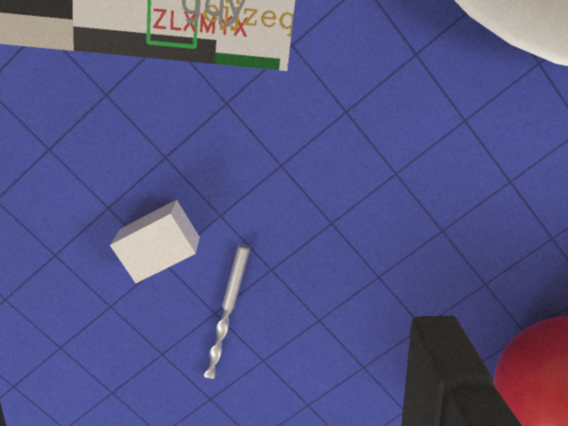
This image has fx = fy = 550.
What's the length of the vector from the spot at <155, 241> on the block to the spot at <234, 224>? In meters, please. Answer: 0.032 m.
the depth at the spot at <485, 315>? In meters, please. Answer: 0.229 m.
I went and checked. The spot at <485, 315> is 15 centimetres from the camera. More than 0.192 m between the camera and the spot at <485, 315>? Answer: No.
